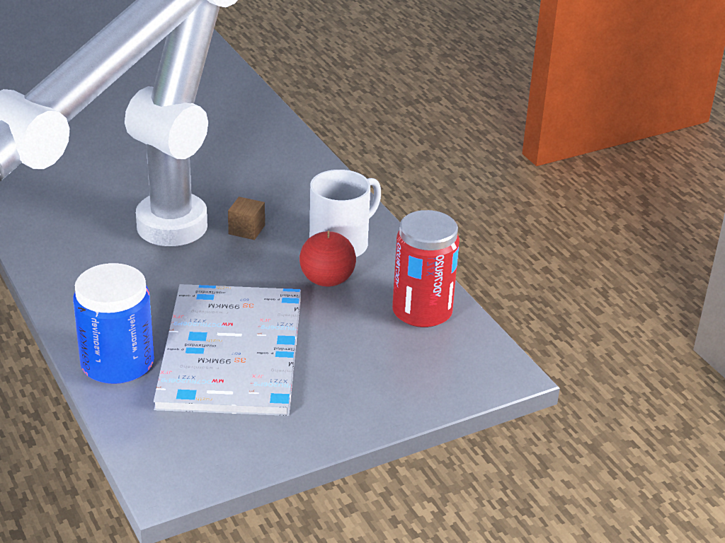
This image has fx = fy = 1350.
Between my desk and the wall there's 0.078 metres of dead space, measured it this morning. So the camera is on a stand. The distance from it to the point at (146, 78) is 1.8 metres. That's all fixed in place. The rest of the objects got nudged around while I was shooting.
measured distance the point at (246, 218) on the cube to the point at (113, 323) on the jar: 0.28 metres
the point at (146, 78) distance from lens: 1.8 metres
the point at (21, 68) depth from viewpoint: 1.81 metres
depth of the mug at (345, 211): 1.44 metres
